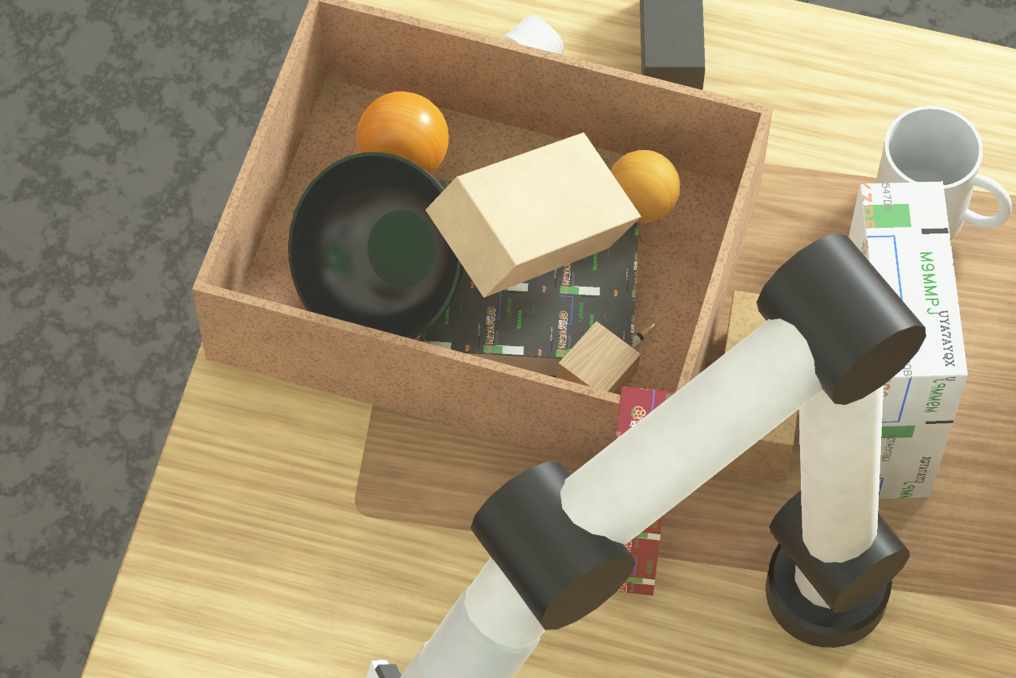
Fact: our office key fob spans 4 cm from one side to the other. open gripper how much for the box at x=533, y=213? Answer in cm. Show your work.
Distance from the camera ≈ 226.6 cm
Edges: (511, 158), (555, 268)
Span in pixels = √((555 - 511)² + (268 - 158)²) = 118 px
Focal length ≈ 2860 px
Actual span = distance from the camera × span in pixels / focal length = 226.6 × 118 / 2860 = 9.3 cm
